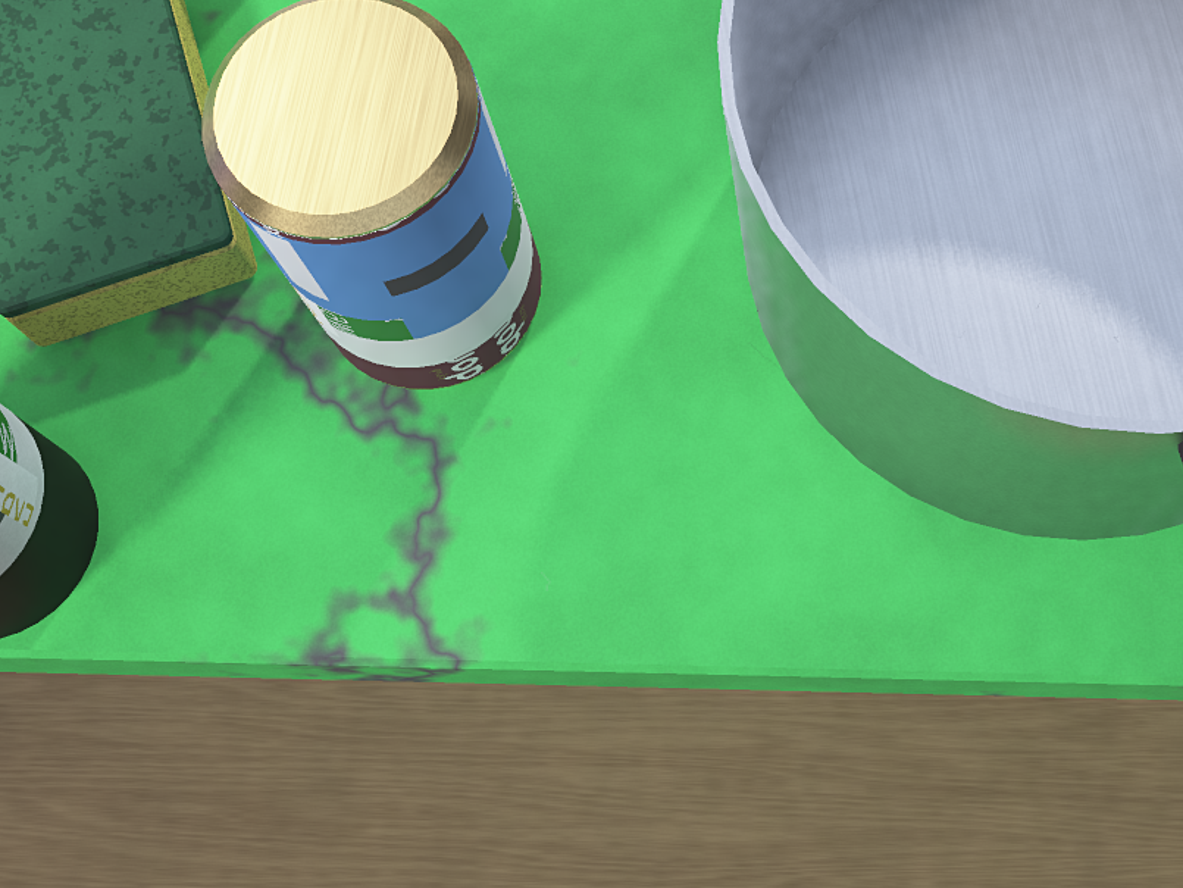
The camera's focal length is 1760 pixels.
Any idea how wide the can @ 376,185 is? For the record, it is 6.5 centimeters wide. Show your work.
Actual size = 6.5 cm (from the question)
There's nothing to calculate: the width is 6.5 cm.
